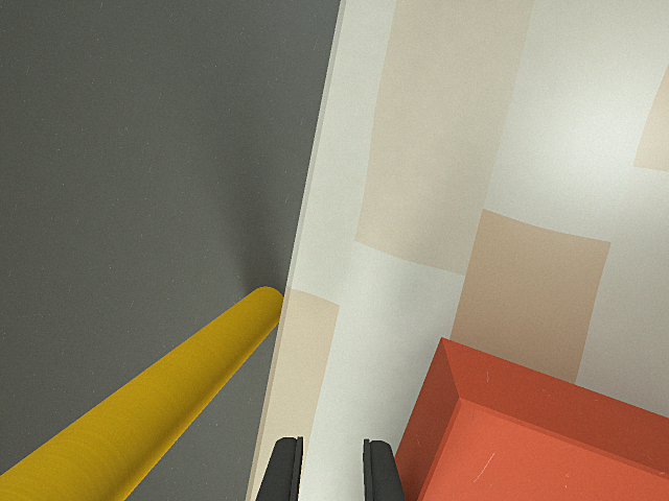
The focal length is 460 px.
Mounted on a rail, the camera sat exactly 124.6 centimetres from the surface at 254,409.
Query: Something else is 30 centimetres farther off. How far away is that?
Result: It works out to 154.6 centimetres.
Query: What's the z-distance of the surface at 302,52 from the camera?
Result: The depth is 110 centimetres.
